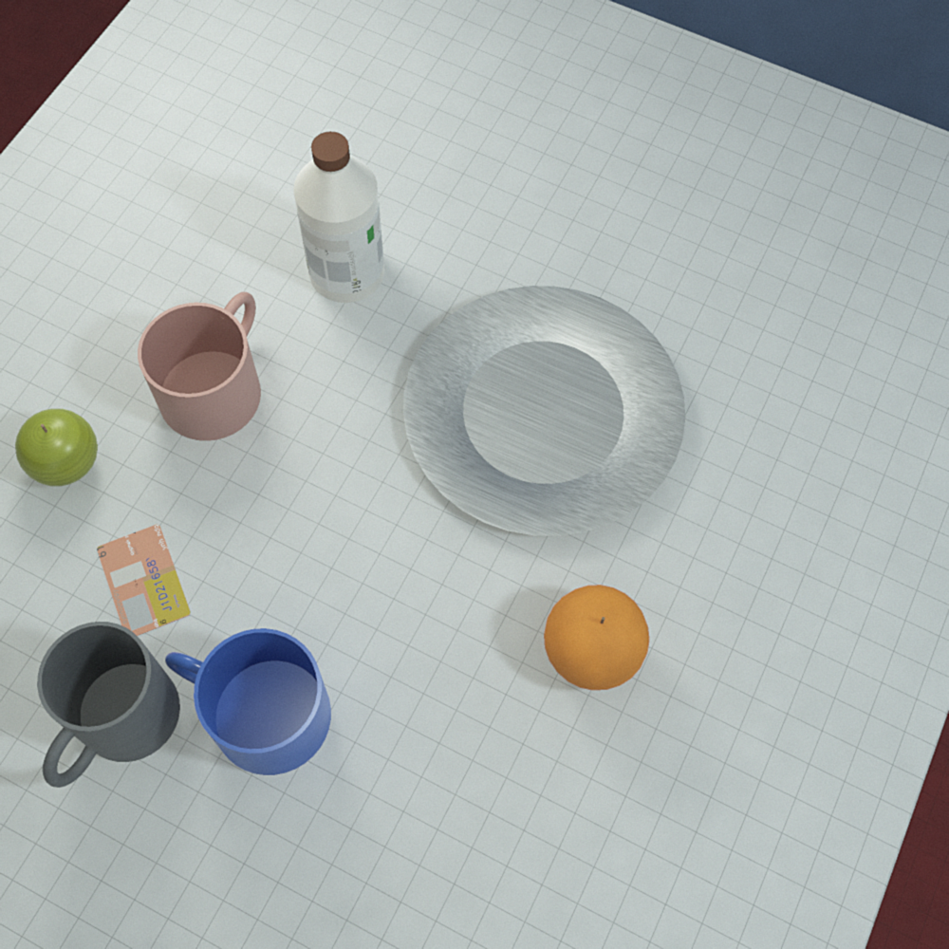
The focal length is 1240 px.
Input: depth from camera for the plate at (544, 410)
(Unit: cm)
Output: 107.6 centimetres
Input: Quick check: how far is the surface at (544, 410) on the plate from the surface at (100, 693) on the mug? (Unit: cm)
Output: 43.3 centimetres
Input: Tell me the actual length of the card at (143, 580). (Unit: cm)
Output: 8.4 centimetres
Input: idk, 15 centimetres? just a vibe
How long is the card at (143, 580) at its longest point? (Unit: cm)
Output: 8.4 centimetres
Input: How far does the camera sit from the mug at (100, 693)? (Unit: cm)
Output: 96.6 centimetres
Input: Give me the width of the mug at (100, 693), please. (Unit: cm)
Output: 8.5 centimetres
